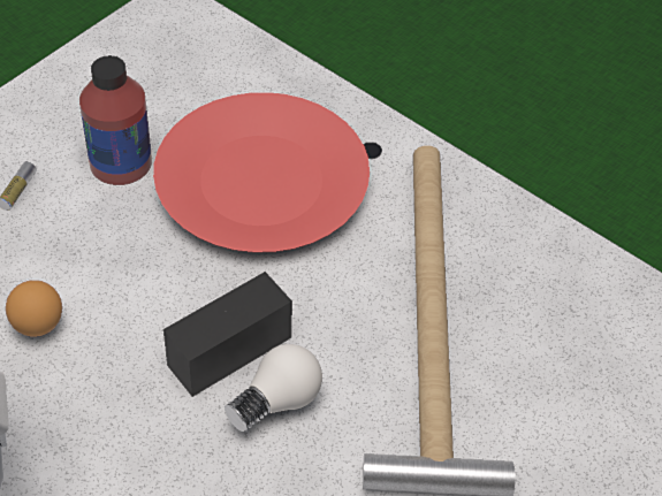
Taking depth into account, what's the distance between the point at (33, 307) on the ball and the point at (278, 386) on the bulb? ~8.2in
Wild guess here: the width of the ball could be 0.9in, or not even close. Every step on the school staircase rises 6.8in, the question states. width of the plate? ~7.6in
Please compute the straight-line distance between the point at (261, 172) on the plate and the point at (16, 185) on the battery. ~8.7in
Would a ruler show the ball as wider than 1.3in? Yes
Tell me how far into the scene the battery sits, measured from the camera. ~44.1in
